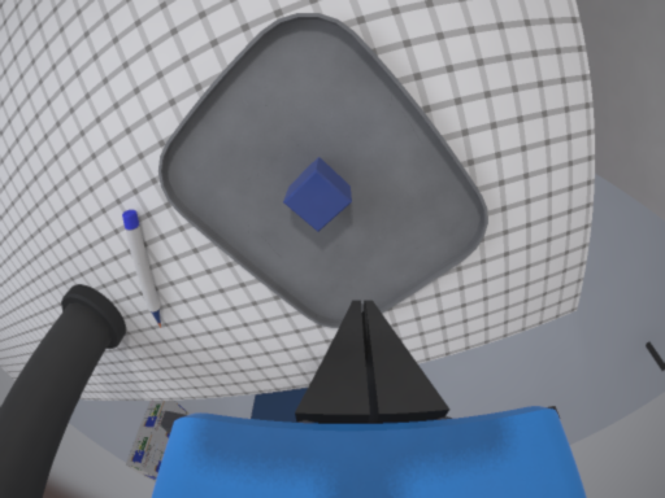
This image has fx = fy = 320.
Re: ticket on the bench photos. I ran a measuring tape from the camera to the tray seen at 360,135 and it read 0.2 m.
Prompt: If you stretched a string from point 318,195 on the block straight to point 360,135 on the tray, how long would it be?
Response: 0.051 m

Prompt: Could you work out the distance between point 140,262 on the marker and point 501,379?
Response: 2.136 m

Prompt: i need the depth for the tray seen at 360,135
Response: 0.2 m

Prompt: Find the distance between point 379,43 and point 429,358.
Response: 0.306 m

